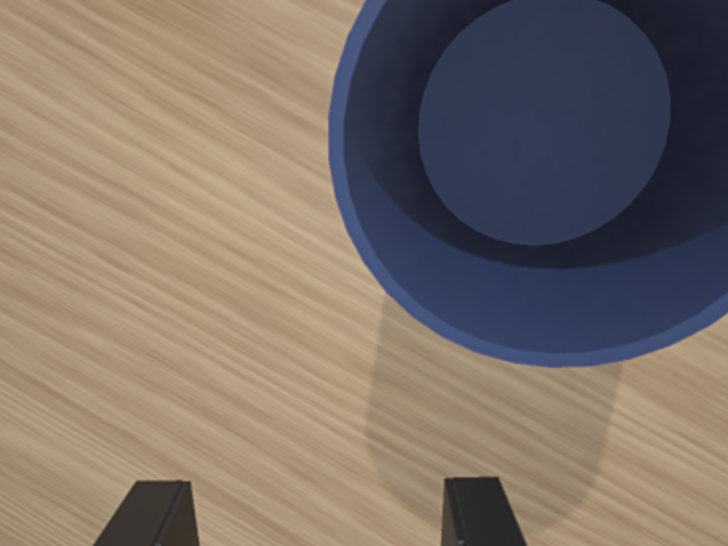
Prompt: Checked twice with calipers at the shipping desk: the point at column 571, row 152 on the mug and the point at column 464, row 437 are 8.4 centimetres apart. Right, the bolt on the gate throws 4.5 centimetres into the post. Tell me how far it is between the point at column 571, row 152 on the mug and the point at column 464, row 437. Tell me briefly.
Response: Straight line: 8.4 centimetres.

